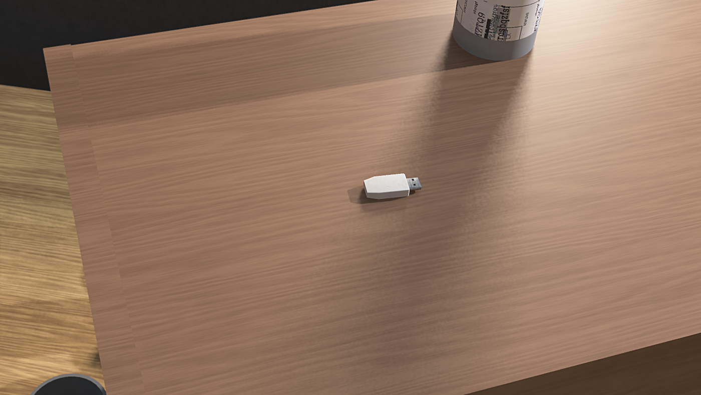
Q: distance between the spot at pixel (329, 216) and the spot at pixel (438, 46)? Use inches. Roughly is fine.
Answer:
6in
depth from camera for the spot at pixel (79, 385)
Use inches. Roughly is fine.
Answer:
33in
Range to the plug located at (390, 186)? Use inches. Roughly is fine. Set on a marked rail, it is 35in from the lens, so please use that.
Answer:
35in
